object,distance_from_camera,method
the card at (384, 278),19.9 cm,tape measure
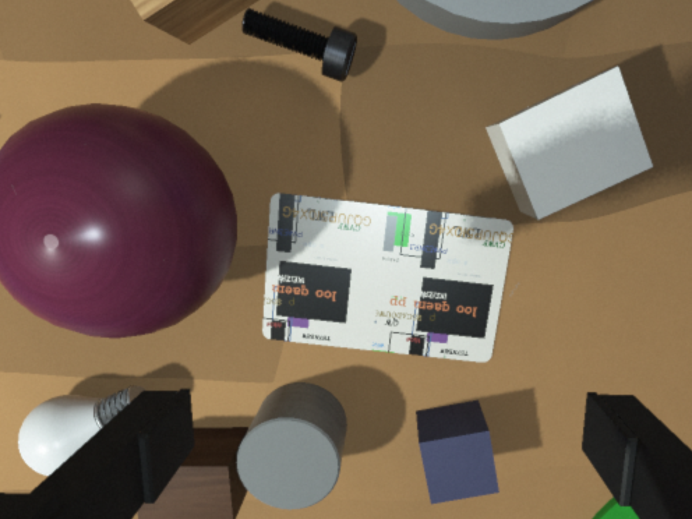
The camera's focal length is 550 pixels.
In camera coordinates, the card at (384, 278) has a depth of 19.9 cm.
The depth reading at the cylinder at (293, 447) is 18.2 cm.
